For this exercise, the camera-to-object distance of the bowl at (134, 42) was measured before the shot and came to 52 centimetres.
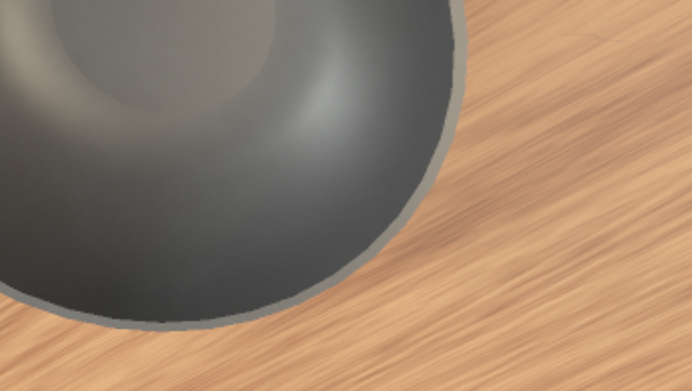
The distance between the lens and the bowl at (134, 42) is 52 centimetres.
